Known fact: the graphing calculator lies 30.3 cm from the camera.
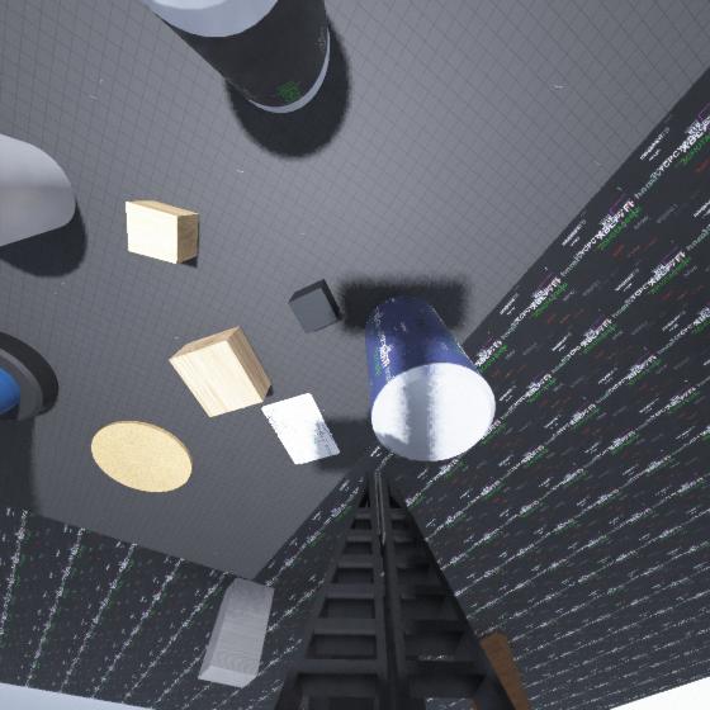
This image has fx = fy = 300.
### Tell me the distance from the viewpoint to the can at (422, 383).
Roughly 14.8 cm.

